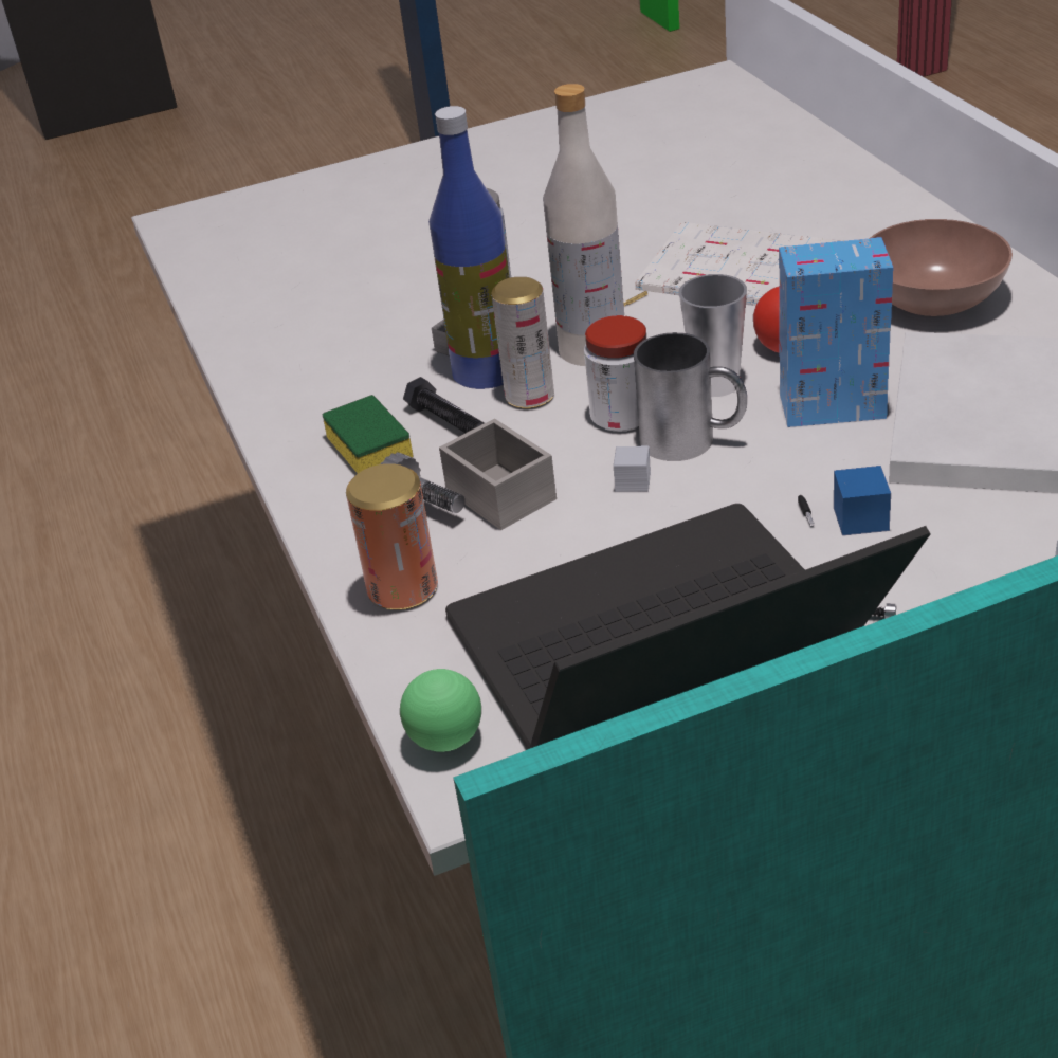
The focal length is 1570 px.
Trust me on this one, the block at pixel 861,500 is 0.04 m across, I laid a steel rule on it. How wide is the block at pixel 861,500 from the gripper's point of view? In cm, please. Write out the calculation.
Real size: about 4.0 cm (given)
Answer: 4.0 cm
